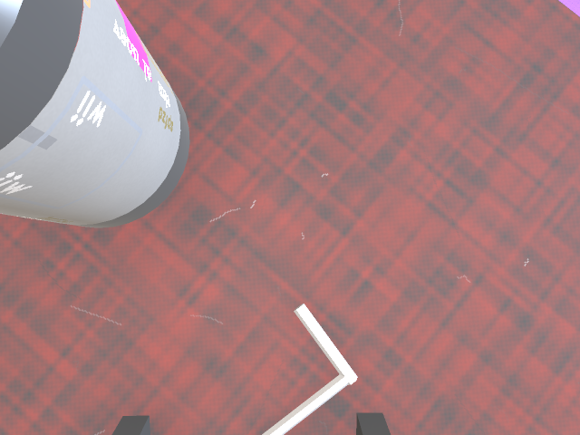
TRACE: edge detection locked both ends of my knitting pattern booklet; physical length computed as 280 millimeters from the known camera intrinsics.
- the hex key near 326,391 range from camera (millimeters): 147
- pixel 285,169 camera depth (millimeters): 158
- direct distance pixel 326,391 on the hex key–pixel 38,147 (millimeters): 116
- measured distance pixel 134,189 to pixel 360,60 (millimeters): 96
